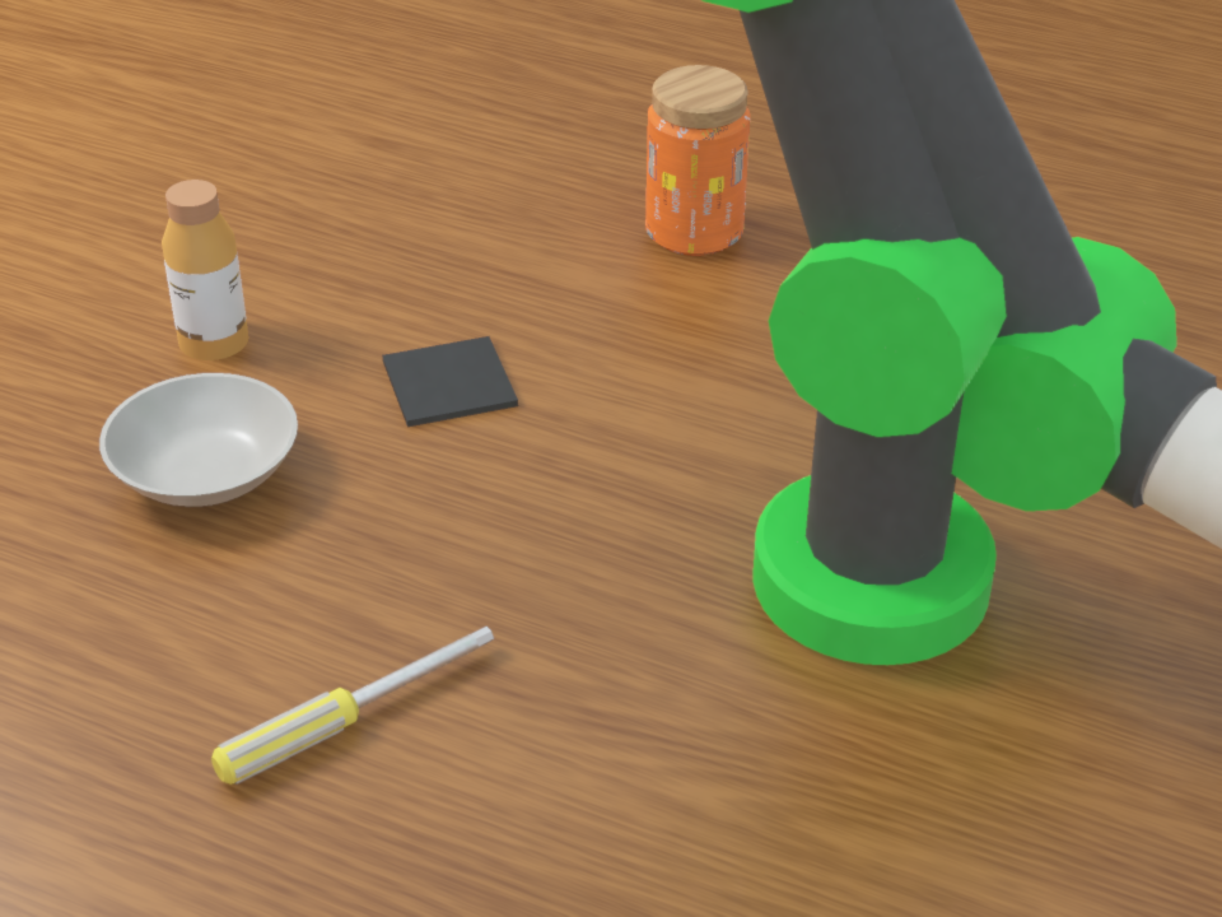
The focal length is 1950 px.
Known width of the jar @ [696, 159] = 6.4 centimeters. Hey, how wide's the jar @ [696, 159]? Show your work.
Actual span = 6.4 cm (given)
There's nothing to calculate: the width is 6.4 cm.
